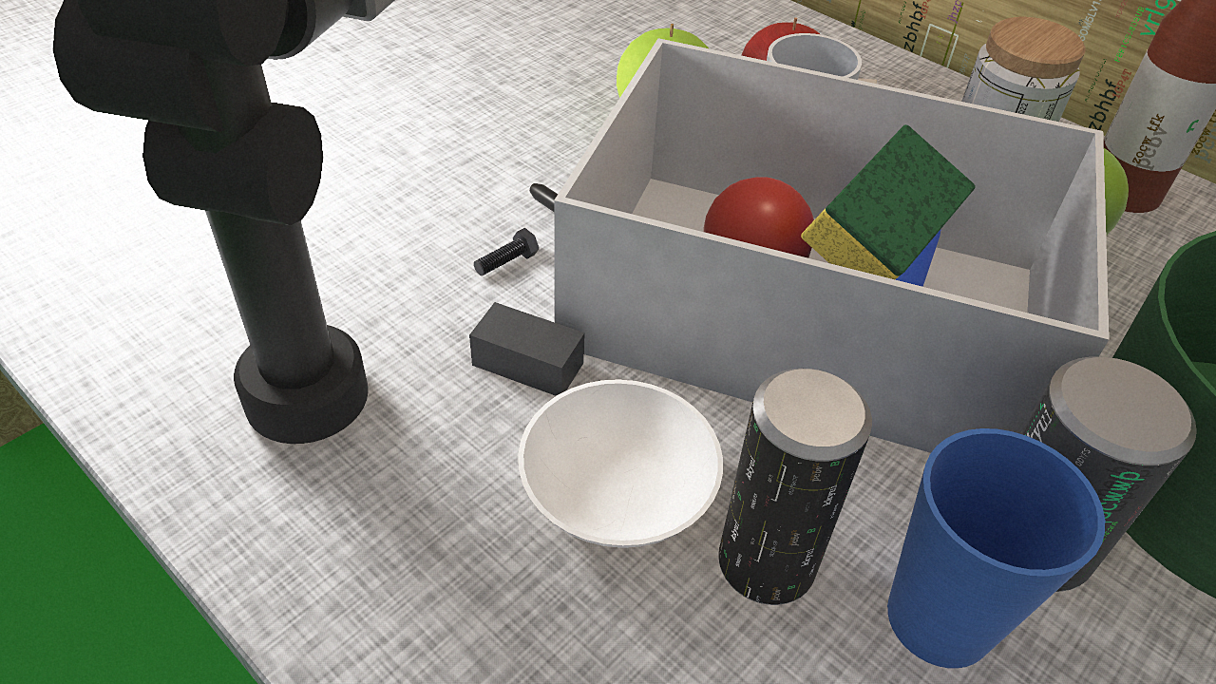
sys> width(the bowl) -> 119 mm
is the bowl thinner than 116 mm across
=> No
